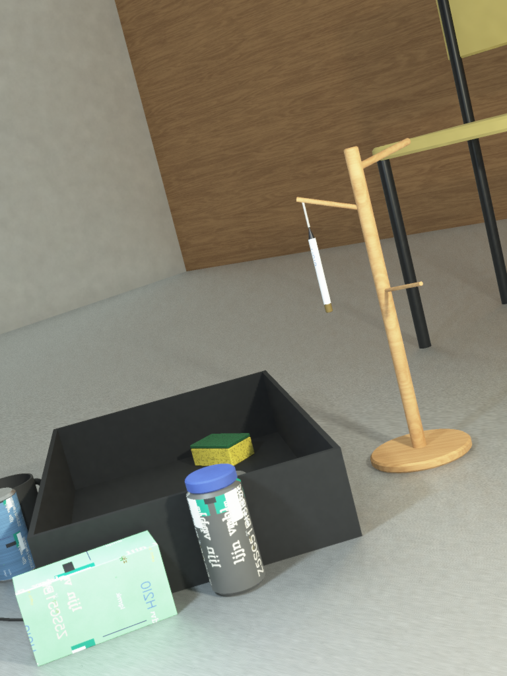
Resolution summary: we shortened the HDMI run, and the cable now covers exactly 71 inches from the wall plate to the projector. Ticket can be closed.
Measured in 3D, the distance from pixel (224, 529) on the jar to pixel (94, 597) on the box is 6.6 inches.
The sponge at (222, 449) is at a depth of 66.7 inches.
